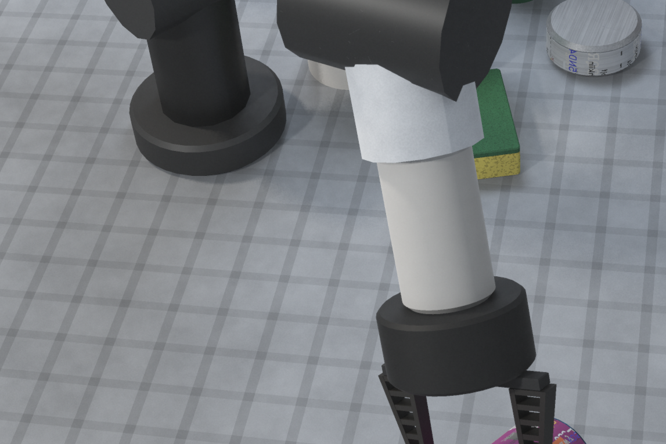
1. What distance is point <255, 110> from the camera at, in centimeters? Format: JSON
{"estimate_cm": 134.4}
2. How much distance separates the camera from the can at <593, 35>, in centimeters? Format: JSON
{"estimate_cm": 137.4}
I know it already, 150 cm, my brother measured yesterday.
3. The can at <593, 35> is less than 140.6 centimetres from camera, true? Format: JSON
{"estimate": false}
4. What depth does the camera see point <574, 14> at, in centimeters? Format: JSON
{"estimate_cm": 152.6}
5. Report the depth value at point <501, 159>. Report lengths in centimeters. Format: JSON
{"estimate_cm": 140.8}
